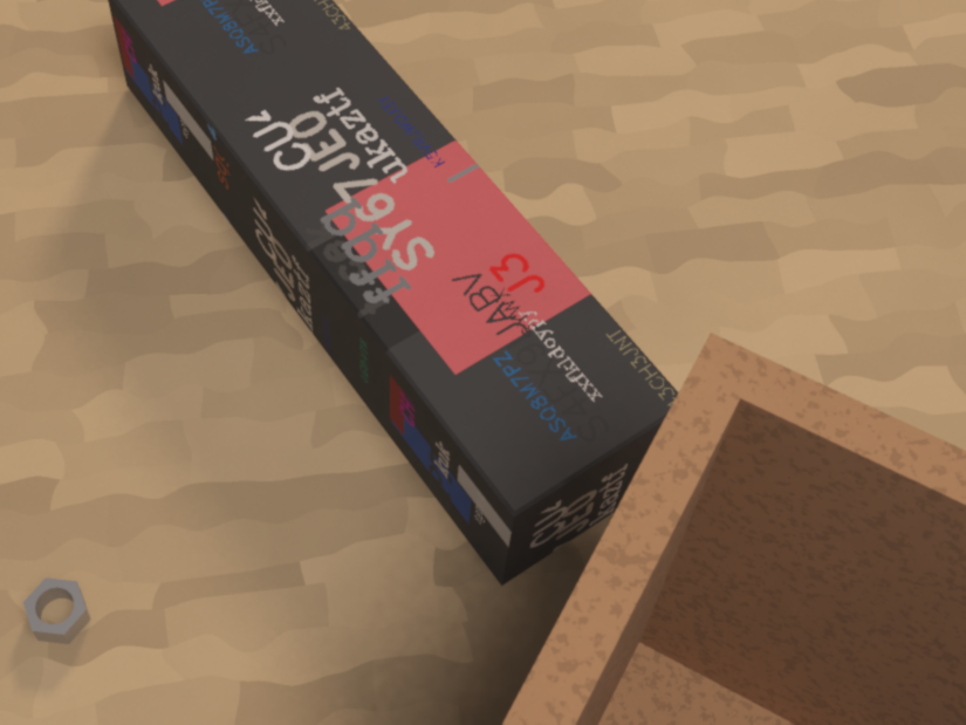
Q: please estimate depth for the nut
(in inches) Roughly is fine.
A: 14 inches
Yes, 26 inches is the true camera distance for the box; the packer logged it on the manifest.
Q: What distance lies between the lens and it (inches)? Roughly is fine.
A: 26 inches
